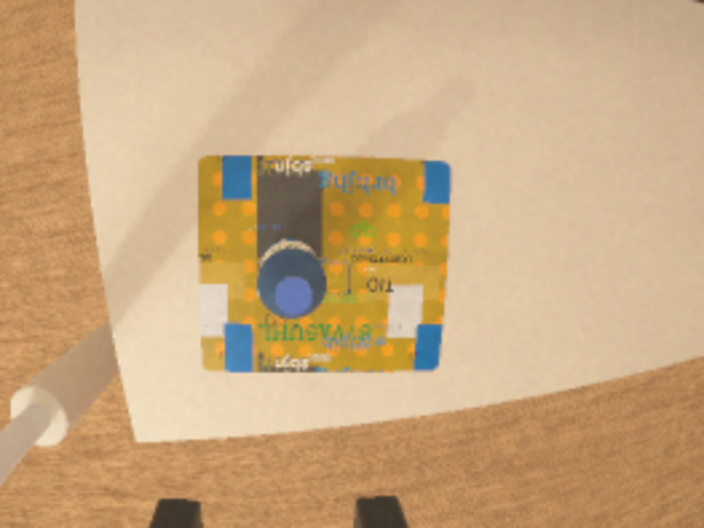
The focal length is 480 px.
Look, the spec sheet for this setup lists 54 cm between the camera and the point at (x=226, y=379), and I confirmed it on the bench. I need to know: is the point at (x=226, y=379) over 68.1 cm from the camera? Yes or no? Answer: no
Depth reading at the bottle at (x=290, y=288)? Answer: 36.9 cm
